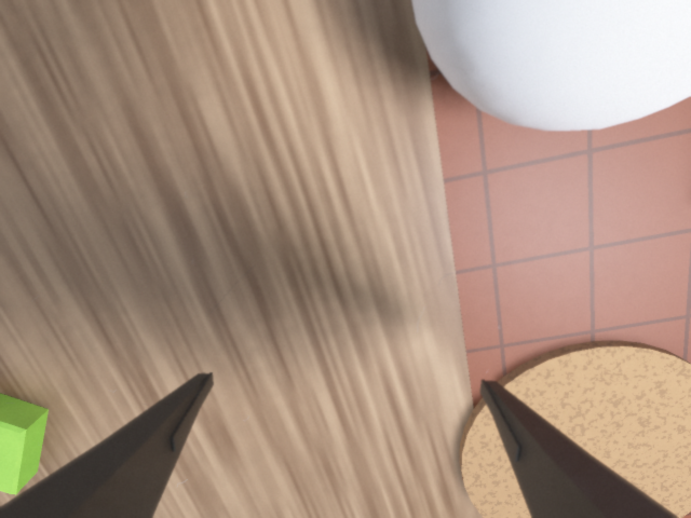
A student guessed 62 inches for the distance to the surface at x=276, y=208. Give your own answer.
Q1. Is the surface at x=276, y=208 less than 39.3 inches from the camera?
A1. Yep

